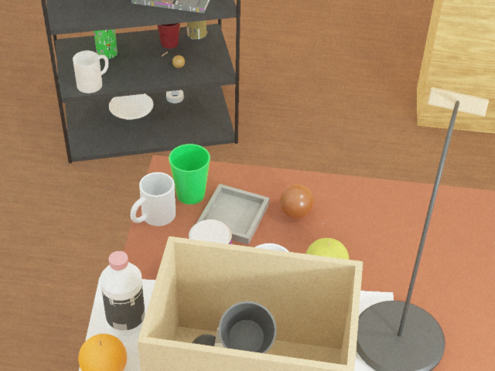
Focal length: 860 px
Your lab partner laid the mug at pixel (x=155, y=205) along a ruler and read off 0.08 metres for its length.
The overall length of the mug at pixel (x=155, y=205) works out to 0.08 metres.
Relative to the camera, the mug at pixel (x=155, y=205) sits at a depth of 1.29 metres.
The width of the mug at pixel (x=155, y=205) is 0.05 metres.
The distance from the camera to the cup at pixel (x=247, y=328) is 1.07 metres.
